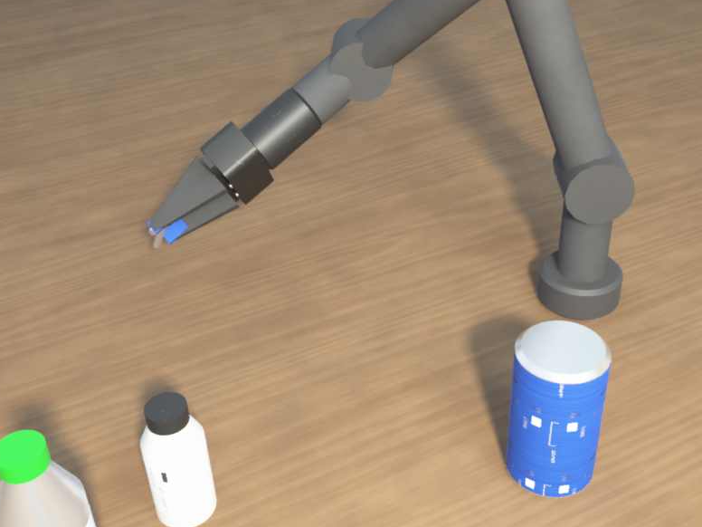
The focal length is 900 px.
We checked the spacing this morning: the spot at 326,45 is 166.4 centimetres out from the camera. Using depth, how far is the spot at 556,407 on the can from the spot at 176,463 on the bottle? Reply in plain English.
The 3D distance between the spot at 556,407 on the can and the spot at 176,463 on the bottle comes to 30.7 centimetres.
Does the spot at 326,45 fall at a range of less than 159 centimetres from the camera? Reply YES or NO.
NO
